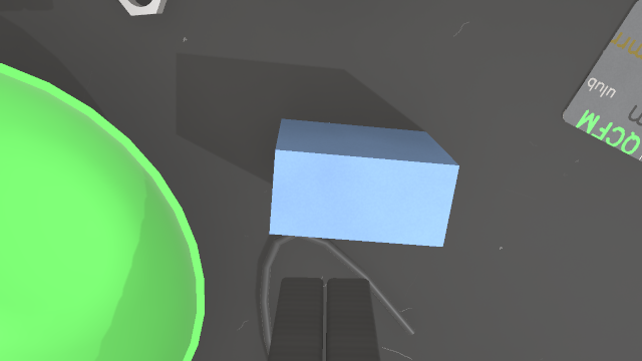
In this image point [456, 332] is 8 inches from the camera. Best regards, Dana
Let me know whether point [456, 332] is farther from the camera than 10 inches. No.
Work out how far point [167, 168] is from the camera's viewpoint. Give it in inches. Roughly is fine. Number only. 7
